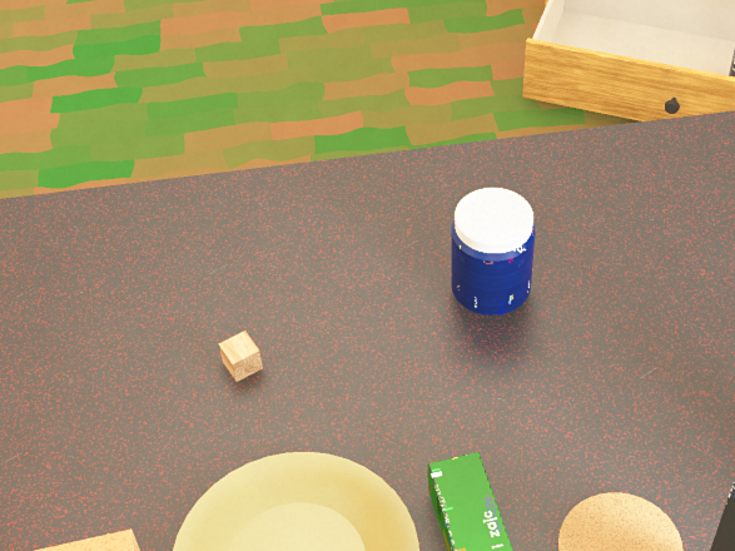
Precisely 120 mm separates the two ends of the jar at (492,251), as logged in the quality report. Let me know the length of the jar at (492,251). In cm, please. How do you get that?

Real span ~ 12.0 cm (from the question)
There's nothing to calculate: the length is 12.0 cm.
